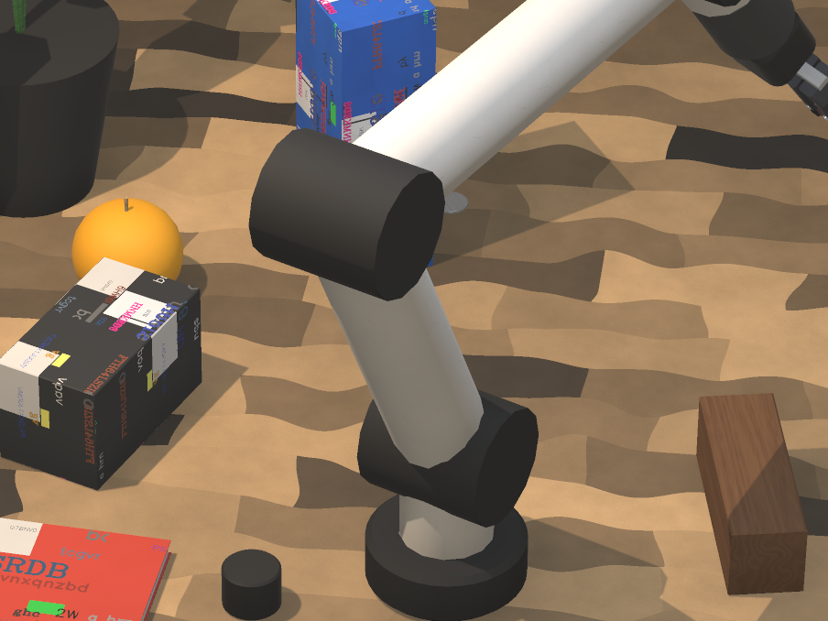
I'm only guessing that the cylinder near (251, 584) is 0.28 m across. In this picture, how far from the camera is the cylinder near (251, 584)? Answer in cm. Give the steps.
Real span: about 3.6 cm
Opposite edges: (222, 585), (280, 585)
Span in pixels = 280 - 222 = 58 px
Focal length: about 5120 px
Depth = focal length * real span / span in pixels = 5120 * 3.6 / 58 = 317.8 cm
